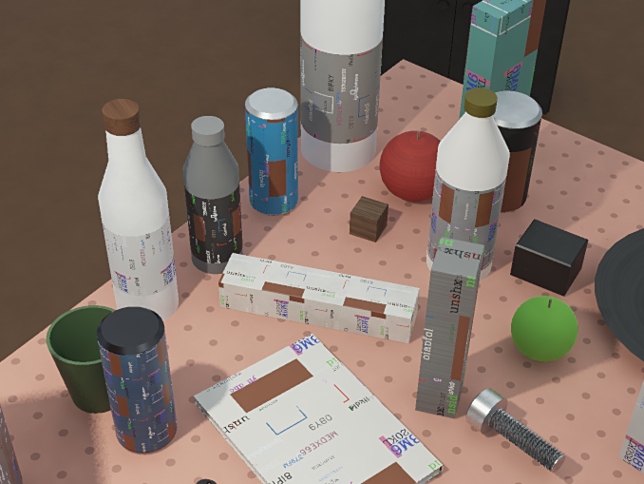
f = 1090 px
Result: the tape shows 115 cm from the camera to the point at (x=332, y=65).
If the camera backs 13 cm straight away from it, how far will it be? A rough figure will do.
128 cm
